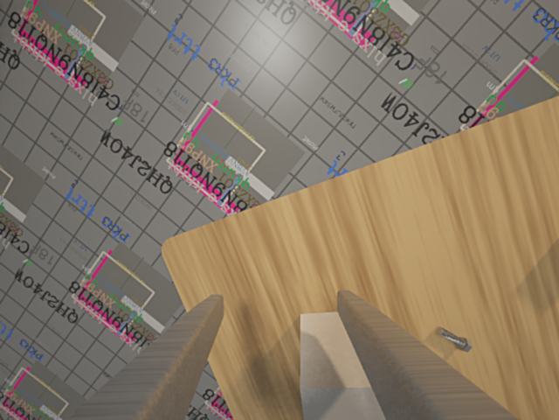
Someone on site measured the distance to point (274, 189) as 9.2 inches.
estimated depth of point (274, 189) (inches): 9.2
